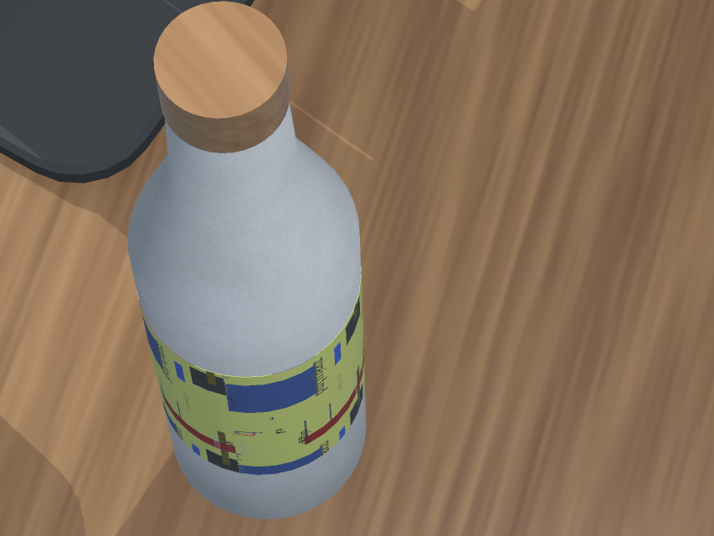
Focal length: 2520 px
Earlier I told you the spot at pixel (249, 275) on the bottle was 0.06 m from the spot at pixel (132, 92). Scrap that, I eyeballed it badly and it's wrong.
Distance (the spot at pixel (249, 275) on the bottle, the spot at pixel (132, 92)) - 0.21 m
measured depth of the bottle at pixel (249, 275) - 0.62 m
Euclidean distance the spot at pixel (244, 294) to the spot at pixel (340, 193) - 0.04 m
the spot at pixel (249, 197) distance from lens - 0.6 m
